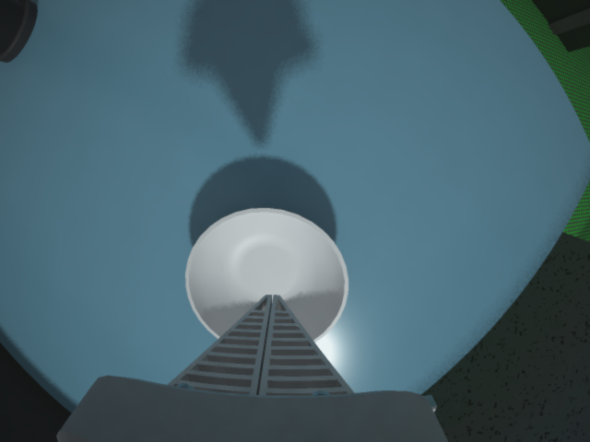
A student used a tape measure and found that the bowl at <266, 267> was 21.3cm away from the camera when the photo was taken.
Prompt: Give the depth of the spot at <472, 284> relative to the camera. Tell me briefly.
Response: The camera is 22.6cm from the spot at <472, 284>.

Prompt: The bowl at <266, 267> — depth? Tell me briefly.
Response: The depth is 21.3cm.

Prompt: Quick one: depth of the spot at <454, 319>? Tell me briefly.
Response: That's 23.3cm.

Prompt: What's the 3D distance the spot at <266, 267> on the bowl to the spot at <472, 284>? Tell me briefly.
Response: It comes to 19.2cm.

